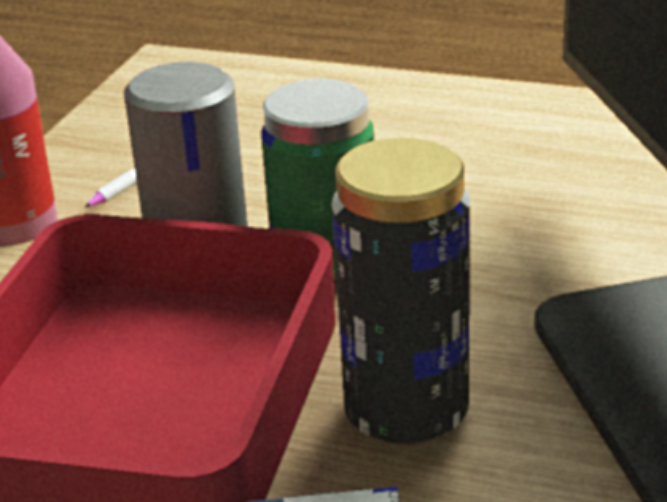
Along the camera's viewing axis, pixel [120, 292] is 32.6 inches out.
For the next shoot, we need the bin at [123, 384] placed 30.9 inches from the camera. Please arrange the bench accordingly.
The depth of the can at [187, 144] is 31 inches.
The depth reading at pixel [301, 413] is 28.4 inches.
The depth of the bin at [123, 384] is 29.4 inches.
